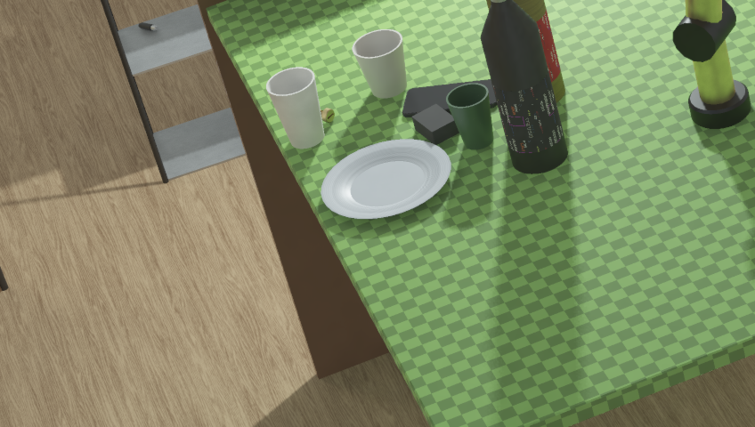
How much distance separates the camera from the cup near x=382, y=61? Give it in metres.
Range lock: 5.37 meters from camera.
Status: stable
5.37 meters.
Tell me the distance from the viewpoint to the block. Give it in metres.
5.26 meters.
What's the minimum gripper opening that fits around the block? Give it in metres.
0.07 meters.
